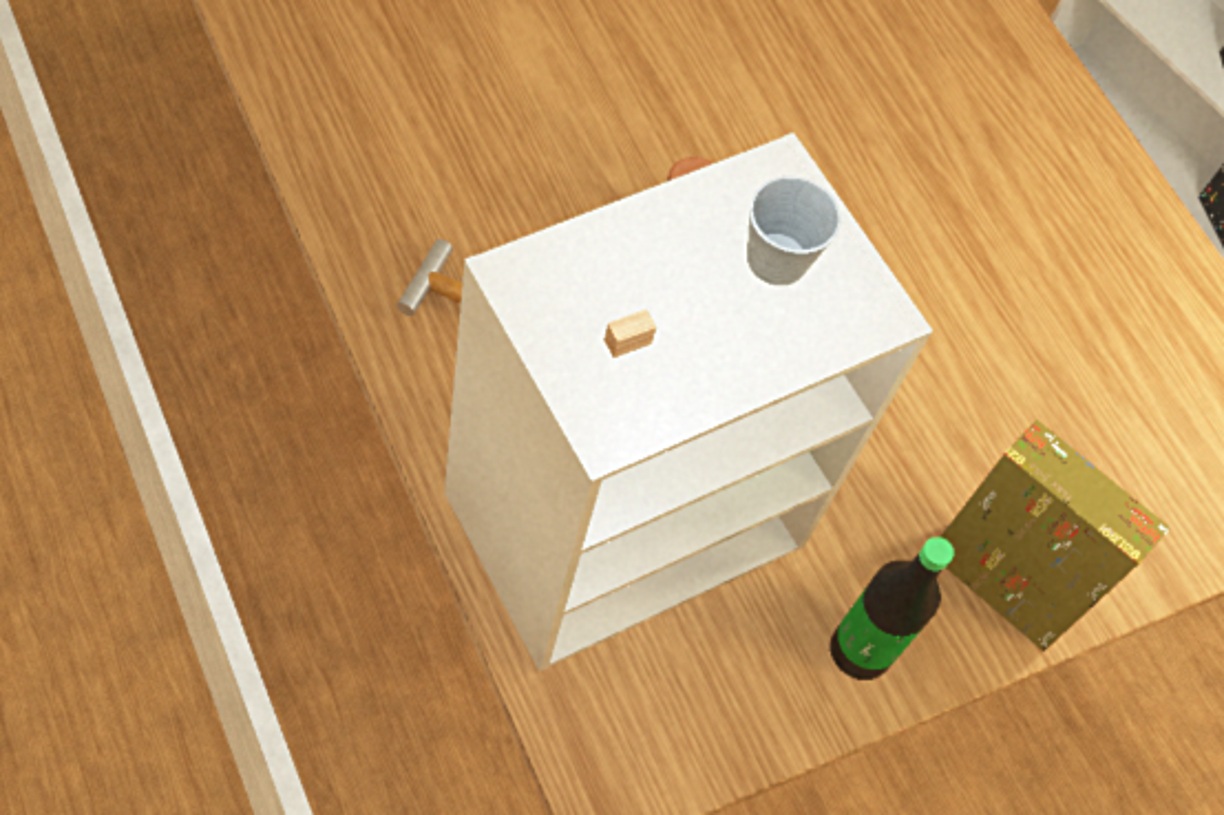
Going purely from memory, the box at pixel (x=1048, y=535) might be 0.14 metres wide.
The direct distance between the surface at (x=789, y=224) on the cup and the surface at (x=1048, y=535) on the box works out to 0.51 metres.
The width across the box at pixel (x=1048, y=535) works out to 0.18 metres.
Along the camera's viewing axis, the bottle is 1.74 metres out.
